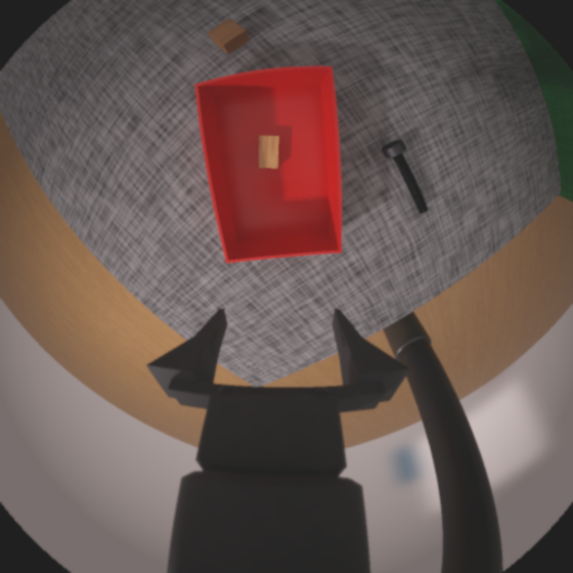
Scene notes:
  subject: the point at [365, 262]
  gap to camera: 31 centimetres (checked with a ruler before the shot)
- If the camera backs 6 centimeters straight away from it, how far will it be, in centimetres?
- 37 centimeters
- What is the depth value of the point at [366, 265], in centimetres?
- Approximately 31.3 centimeters
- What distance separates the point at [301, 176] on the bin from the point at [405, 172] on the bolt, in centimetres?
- Approximately 12.8 centimeters
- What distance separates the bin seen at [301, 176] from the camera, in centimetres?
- Approximately 24.2 centimeters
